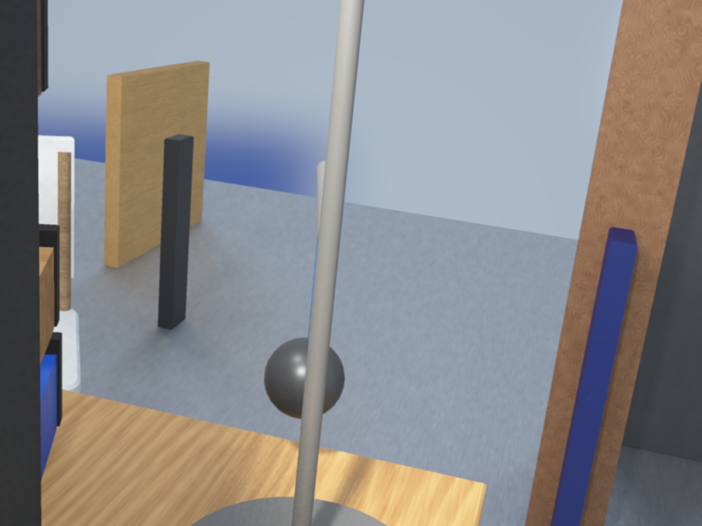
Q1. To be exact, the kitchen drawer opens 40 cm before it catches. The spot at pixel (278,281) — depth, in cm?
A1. 368.9

